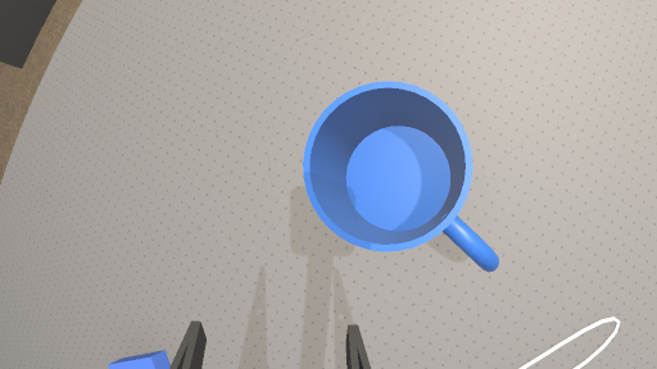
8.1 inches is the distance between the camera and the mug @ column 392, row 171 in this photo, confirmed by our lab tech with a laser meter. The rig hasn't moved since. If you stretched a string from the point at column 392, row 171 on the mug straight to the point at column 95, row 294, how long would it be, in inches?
8.6 inches
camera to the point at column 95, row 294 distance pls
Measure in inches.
9.8 inches
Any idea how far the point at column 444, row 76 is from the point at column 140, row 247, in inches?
8.3 inches
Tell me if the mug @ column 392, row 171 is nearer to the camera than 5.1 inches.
no
